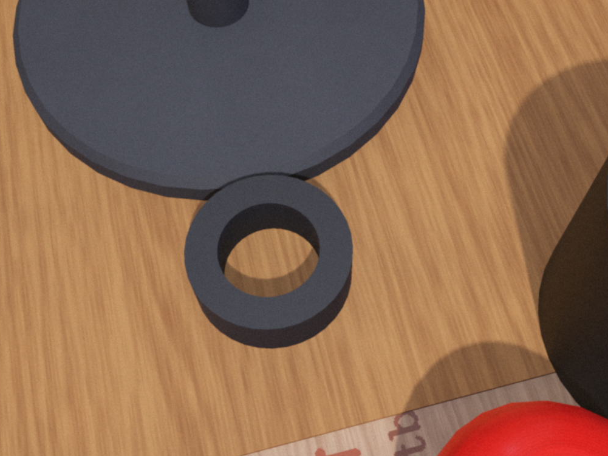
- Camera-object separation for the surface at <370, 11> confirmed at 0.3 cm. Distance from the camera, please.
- I think there's been a mix-up: it looks like 0.304 m, not 0.3 cm.
